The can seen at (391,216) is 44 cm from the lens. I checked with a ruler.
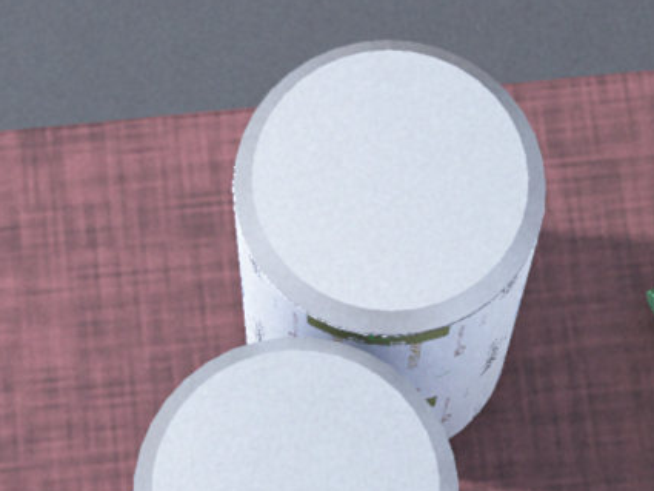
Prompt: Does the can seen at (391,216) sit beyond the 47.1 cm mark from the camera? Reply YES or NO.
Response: NO.

